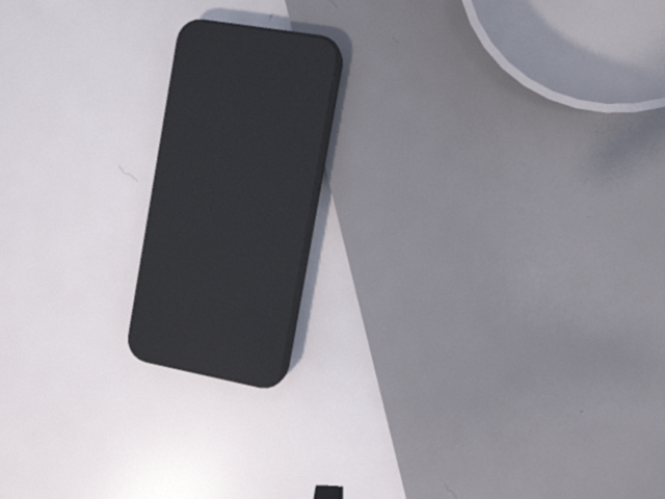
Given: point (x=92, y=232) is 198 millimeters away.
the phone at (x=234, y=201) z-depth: 182 millimeters
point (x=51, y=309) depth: 201 millimeters
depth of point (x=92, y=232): 198 millimeters
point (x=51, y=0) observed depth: 199 millimeters
